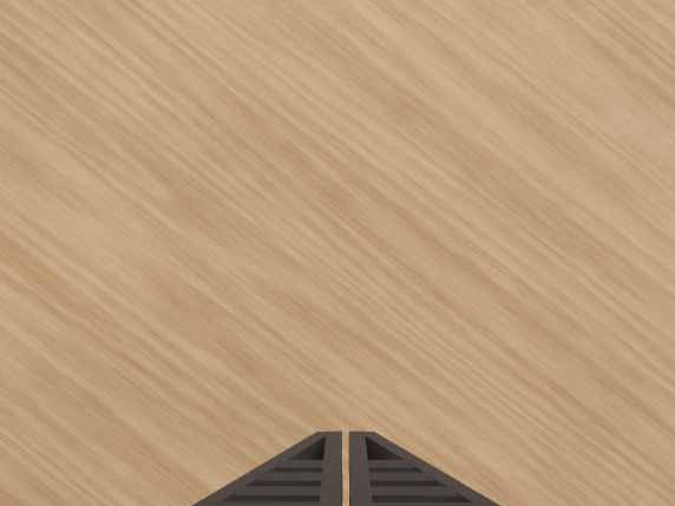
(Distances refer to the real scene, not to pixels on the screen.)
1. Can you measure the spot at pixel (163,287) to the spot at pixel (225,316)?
It's about 0.017 meters.
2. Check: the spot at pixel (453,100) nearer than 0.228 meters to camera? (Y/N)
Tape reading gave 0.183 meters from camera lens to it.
Y
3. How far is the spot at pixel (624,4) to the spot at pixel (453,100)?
I get 0.049 meters.
